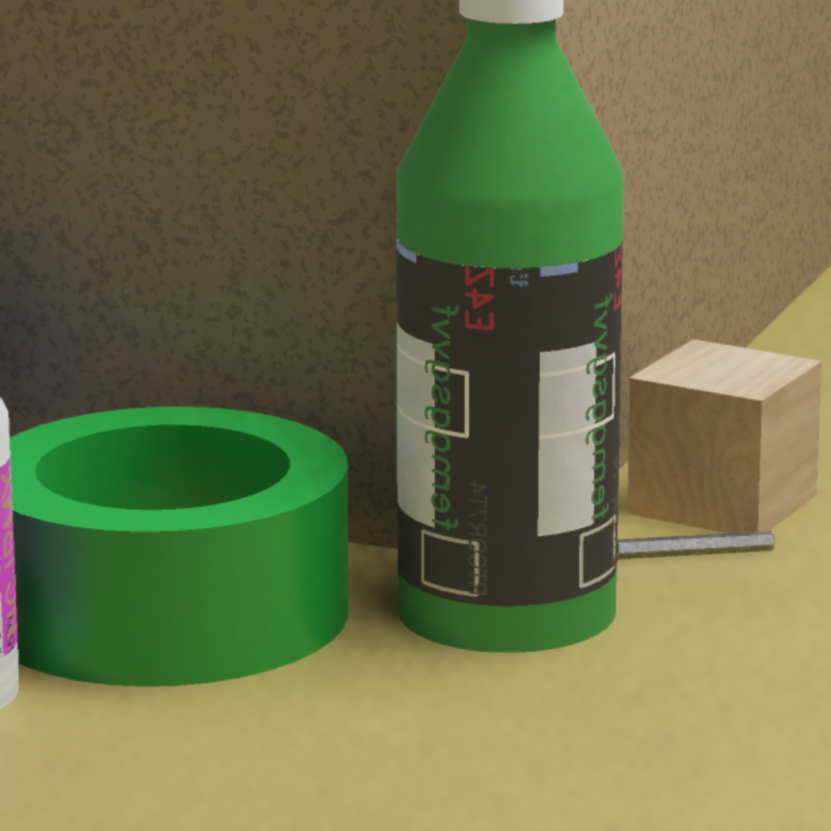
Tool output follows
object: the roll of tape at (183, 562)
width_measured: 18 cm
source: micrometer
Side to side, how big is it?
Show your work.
Physical size = 18.0 cm (as stated)
Answer: 18.0 cm
